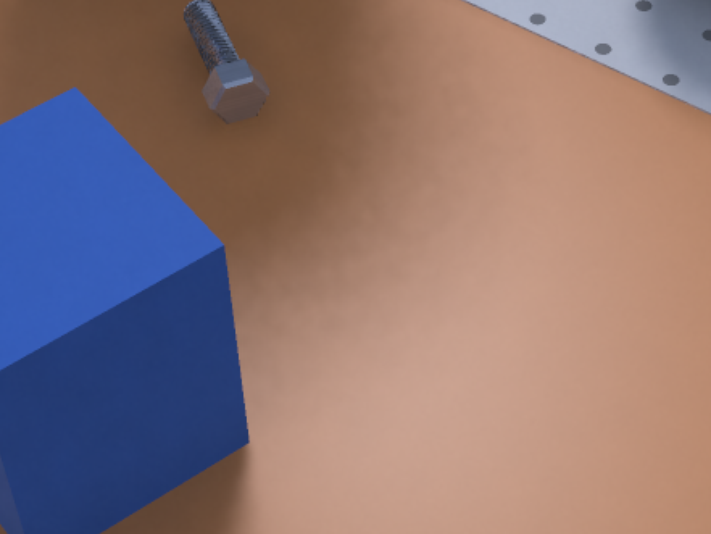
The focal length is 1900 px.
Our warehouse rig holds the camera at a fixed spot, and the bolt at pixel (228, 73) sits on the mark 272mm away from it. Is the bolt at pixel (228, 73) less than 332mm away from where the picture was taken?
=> Yes.
